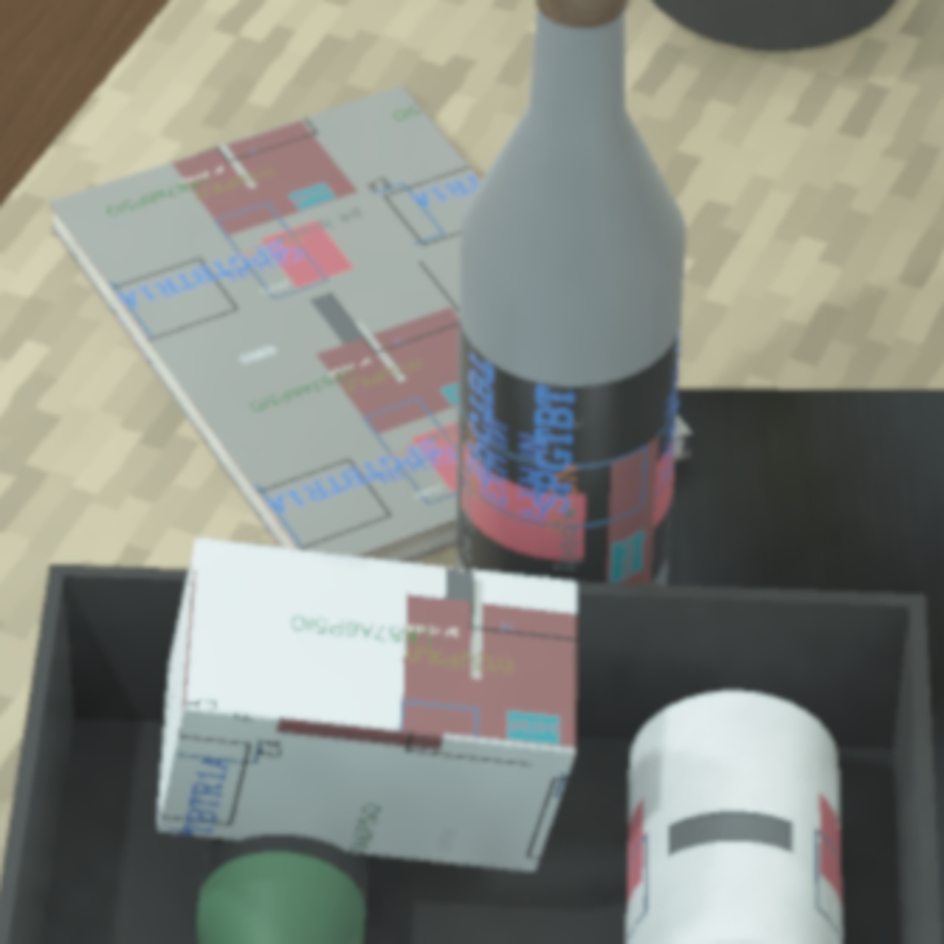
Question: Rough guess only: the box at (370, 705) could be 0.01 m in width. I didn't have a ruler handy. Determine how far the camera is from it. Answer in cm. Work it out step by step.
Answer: Real size ~ 13.0 cm
Edge pixels: (171, 684), (574, 728)
Size in pixels = sqrt((574 - 171)**2 + (728 - 684)**2) = 405 px
Focal length ~ 4510 px
Depth = focal length * real size / size in pixels = 4510 * 13.0 / 405 = 144.8 cm
